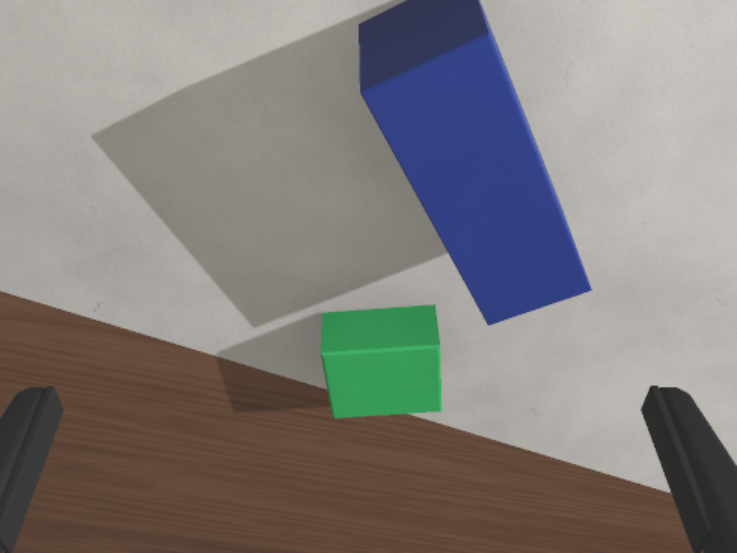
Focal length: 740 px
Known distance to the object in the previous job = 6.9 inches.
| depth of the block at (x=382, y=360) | 9.3 inches. |
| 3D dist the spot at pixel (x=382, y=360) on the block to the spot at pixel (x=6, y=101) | 5.2 inches. |
